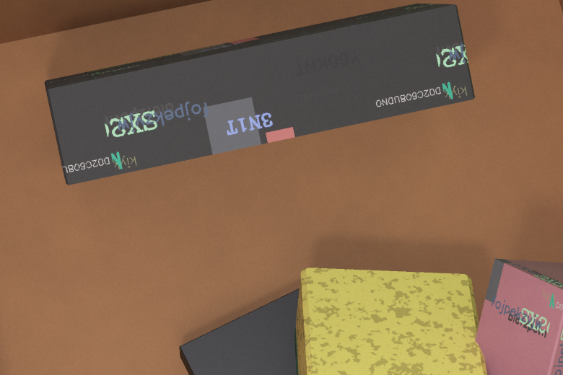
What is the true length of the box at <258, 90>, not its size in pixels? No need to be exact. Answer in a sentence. Along its longest axis, the box at <258, 90> measures 17cm.
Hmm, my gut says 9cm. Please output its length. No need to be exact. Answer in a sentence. Along its longest axis, the box at <258, 90> measures 17cm.
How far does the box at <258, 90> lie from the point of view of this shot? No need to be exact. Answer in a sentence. The box at <258, 90> sits 92cm from the camera.
